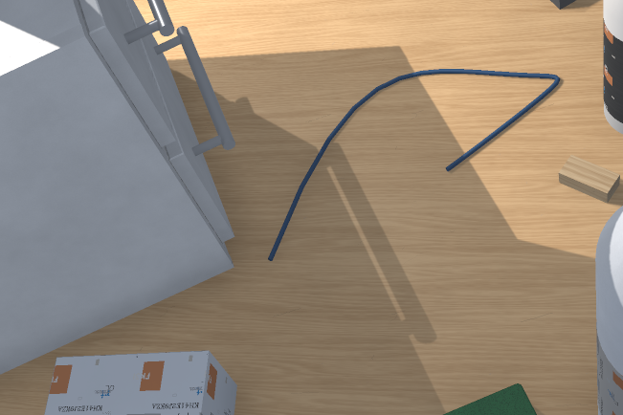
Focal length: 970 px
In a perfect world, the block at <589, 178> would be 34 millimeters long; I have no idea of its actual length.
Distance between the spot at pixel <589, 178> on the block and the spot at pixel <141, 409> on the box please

Roughly 393 millimeters

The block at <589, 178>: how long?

Roughly 45 millimeters

